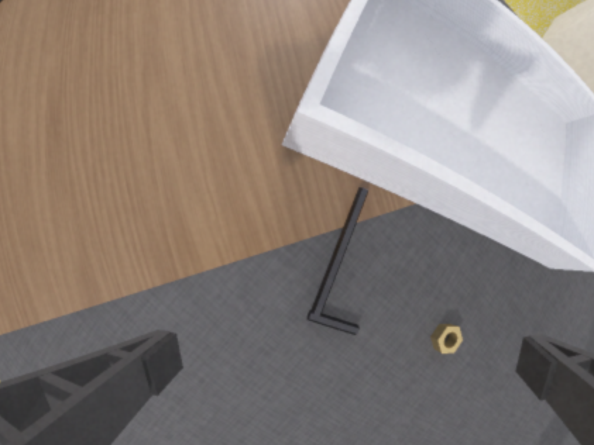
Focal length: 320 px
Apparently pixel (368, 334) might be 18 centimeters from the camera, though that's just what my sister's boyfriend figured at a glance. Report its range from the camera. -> About 18.8 centimeters
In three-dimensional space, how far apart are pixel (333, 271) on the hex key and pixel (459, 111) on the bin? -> About 15 centimeters
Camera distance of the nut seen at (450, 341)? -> About 19.4 centimeters
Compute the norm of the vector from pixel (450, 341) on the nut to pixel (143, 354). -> About 19.8 centimeters
